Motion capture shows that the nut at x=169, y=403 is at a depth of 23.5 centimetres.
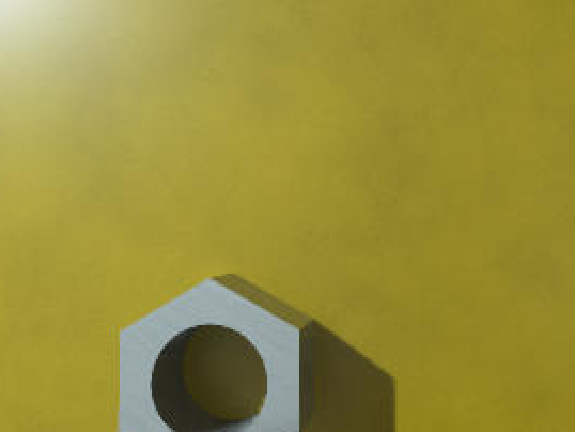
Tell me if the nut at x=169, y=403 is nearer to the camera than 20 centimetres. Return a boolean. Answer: false
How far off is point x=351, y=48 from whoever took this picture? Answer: 24.4 centimetres
